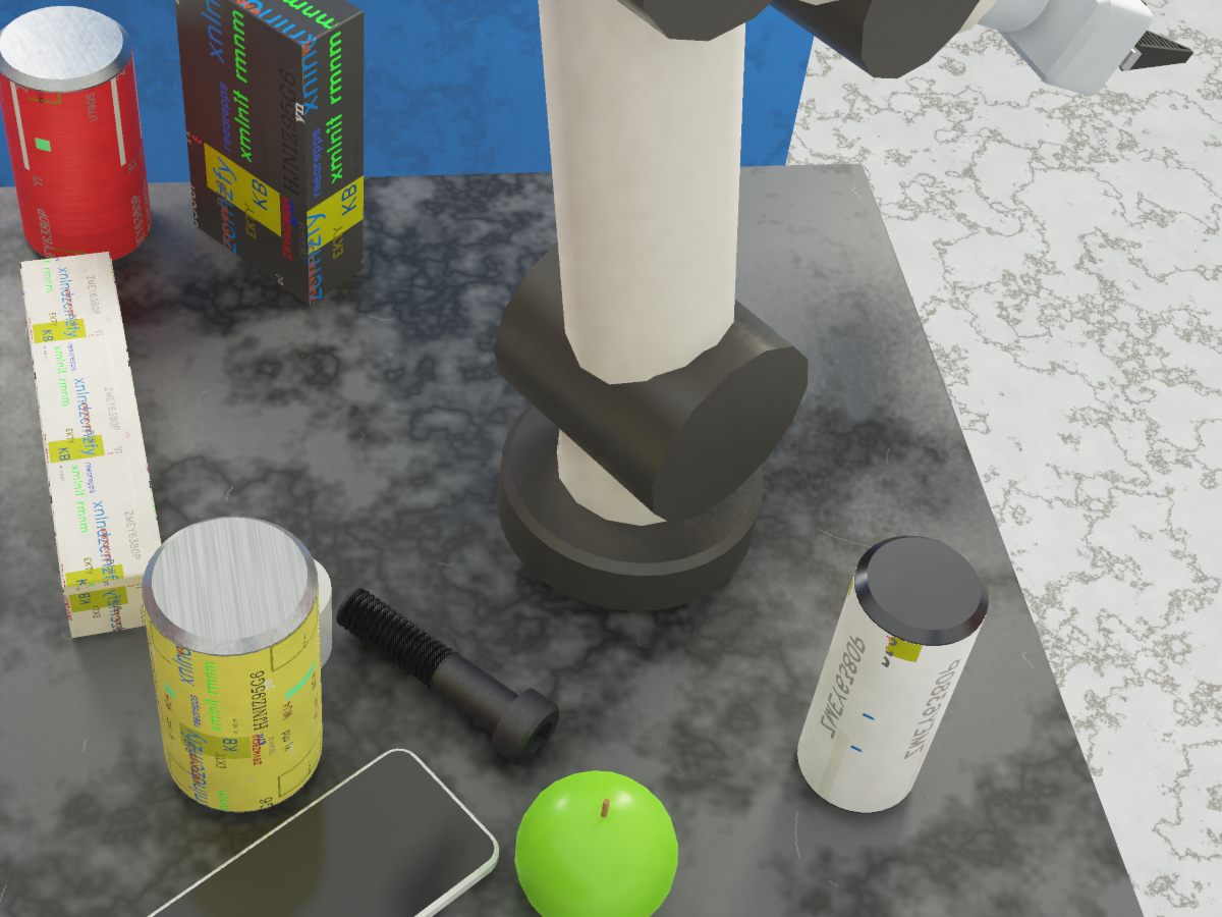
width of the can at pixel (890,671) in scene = 5.1 cm
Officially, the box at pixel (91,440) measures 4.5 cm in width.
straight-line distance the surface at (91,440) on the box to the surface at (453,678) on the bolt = 21.1 cm
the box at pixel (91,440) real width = 4.5 cm
